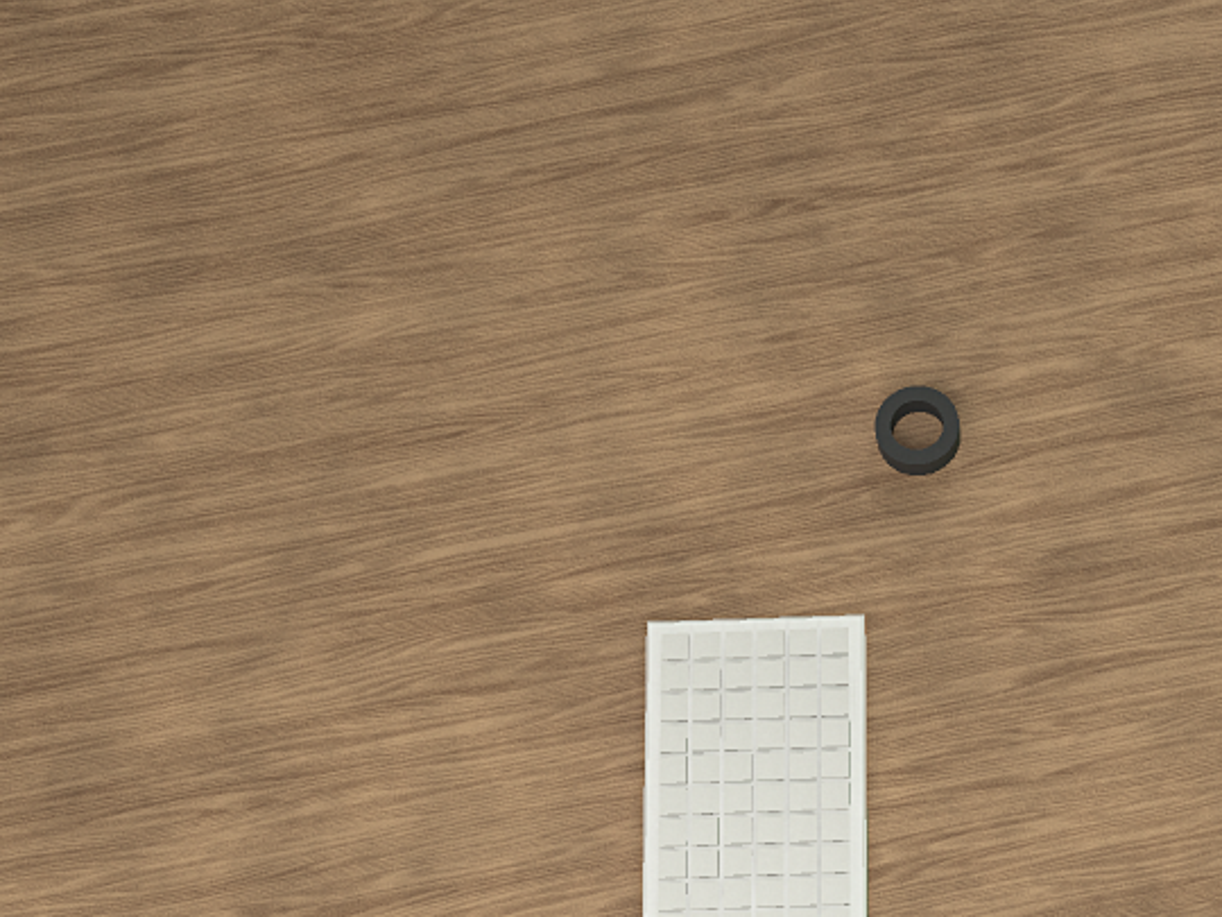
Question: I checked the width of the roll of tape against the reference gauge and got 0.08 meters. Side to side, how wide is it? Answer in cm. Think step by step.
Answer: True size = 8.0 cm, as given
There's nothing to calculate: the width is 8.0 cm.
